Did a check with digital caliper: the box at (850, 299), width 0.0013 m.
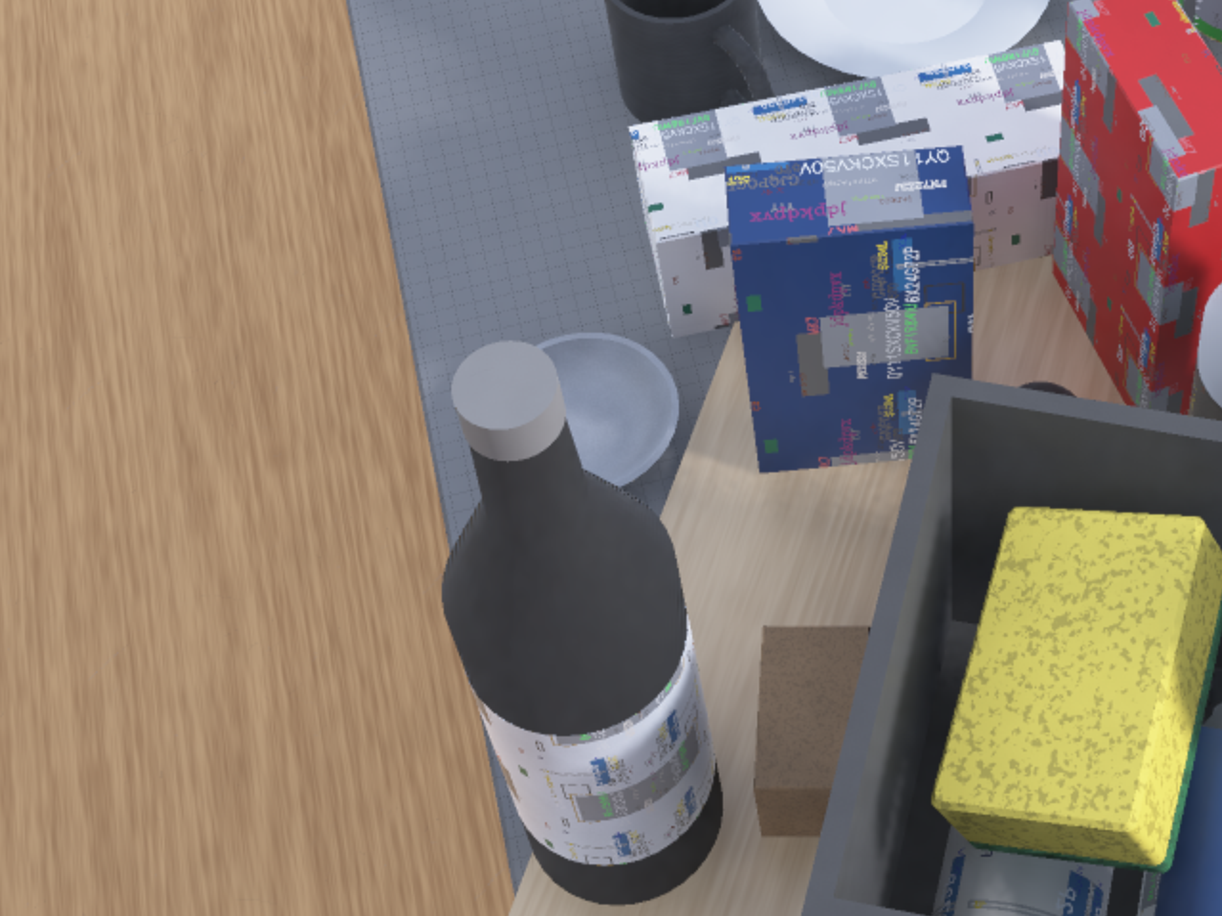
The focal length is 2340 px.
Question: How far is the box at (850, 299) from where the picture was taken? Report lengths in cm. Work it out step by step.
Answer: 0.0013 m can't be right, so I'll go by the picture.
True span ~ 9.0 cm
Opposite edges: (740, 320), (972, 299)
Apparent span = sqrt((972 - 740)**2 + (320 - 299)**2) = 233 px
Distance = focal length * true span / apparent span = 2340 * 9.0 / 233 = 90.4 cm
